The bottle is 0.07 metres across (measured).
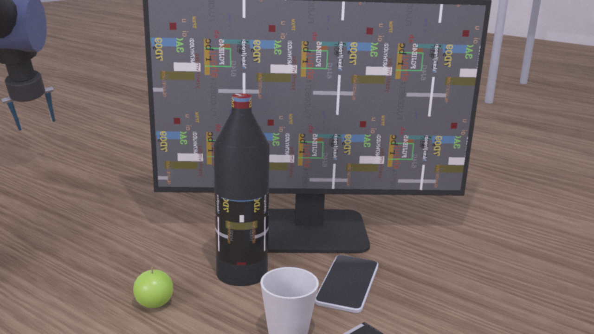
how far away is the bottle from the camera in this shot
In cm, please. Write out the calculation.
Physical span ~ 7.0 cm, as given
Endpoints: (214, 189), (268, 189)
Span in the image = 268 - 214 = 54 px
Focal length ~ 620 px
Distance = focal length * physical span / span in the image = 620 * 7.0 / 54 = 80.4 cm
